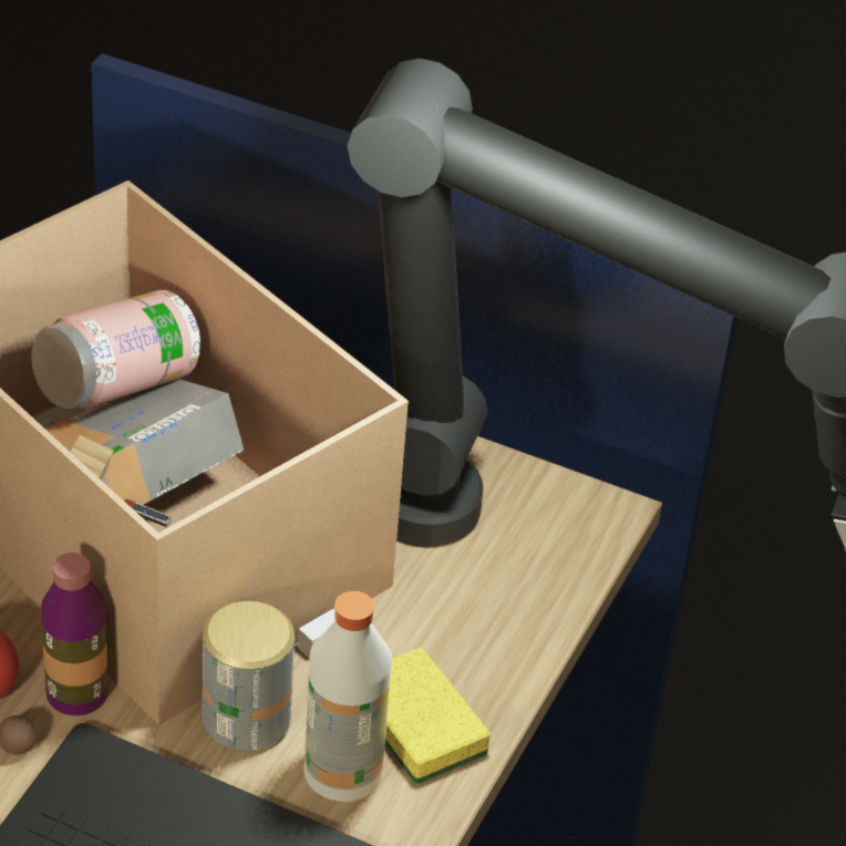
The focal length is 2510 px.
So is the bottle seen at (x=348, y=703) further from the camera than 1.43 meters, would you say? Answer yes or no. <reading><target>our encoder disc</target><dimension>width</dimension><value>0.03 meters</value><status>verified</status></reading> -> yes
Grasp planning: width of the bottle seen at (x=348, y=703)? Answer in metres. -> 0.06 meters
